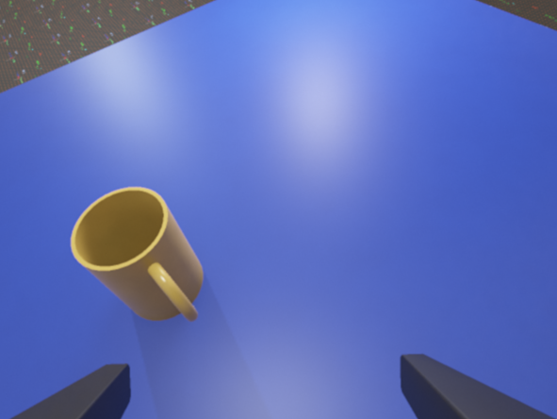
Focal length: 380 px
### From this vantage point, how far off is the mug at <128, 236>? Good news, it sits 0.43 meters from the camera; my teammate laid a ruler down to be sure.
0.43 meters

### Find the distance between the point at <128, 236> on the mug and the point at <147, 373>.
0.147 meters

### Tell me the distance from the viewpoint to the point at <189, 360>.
0.4 meters

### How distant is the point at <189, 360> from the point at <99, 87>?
0.566 meters

